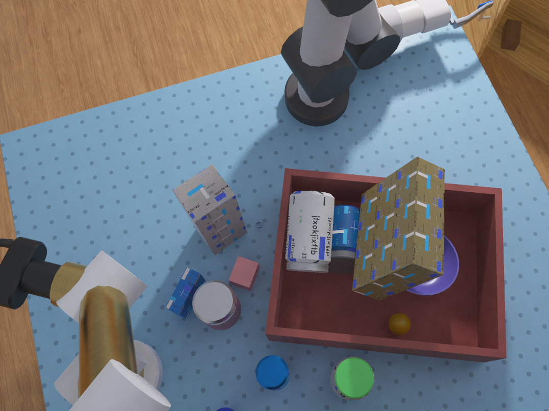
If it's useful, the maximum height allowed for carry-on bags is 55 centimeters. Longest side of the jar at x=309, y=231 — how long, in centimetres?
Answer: The longest visible dimension of the jar at x=309, y=231 is 14 centimeters.
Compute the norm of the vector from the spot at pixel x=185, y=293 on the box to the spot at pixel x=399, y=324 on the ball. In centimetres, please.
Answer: As the crow flies, the spot at pixel x=185, y=293 on the box to the spot at pixel x=399, y=324 on the ball is 39 centimeters.
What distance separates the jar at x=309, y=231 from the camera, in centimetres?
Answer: The range from the camera to the jar at x=309, y=231 is 96 centimeters.
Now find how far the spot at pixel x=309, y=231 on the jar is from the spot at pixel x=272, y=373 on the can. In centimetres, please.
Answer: The 3D distance between the spot at pixel x=272, y=373 on the can and the spot at pixel x=309, y=231 on the jar comes to 24 centimeters.
